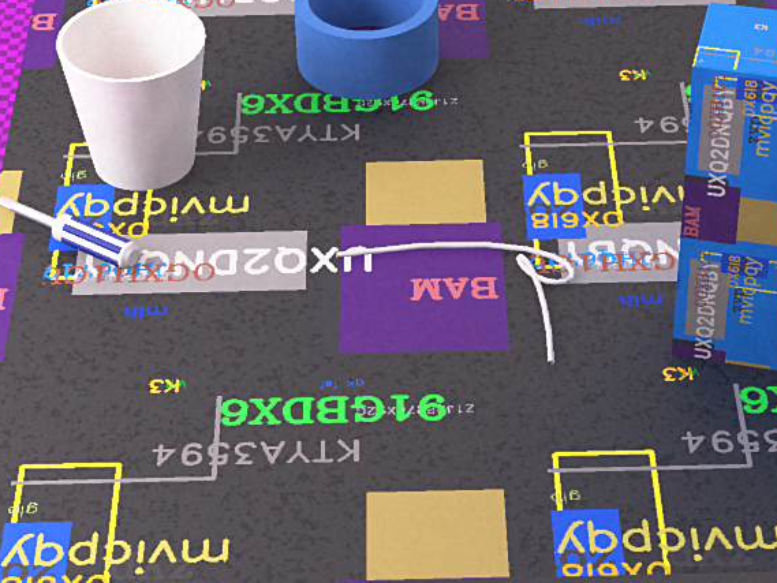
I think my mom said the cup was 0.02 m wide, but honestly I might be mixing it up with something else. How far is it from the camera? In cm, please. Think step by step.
Actual size ~ 7.8 cm
Edges: (78, 112), (200, 73)
Size in the image = sqrt((200 - 78)**2 + (112 - 73)**2) = 128 px
Focal length ~ 2360 px
Depth = focal length * actual size / size in the image = 2360 * 7.8 / 128 = 143.8 cm
